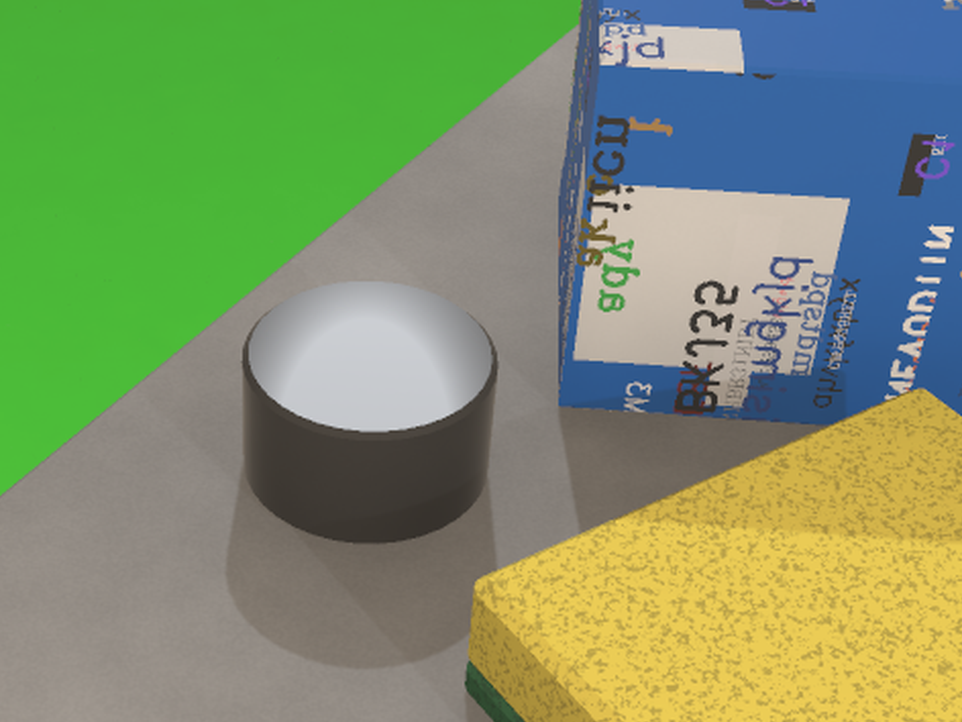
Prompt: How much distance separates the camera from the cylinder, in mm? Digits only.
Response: 324

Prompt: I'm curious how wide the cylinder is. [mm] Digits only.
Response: 41

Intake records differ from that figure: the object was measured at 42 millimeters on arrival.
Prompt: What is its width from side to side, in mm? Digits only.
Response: 42

